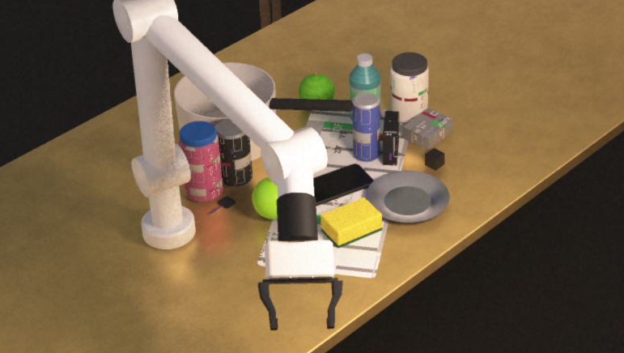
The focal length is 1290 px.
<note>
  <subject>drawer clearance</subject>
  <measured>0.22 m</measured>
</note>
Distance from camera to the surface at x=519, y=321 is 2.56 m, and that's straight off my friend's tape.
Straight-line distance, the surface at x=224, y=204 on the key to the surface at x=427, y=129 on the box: 0.36 m.
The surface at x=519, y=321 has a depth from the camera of 2.56 m.
